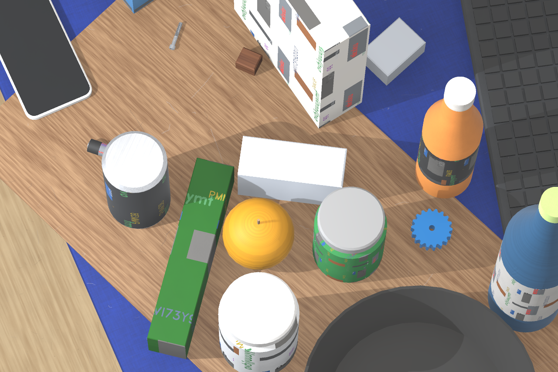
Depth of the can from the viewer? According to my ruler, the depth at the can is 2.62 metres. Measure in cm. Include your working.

Depth = 262.0 cm (your figure)
There's nothing to calculate: the depth is 262.0 cm.
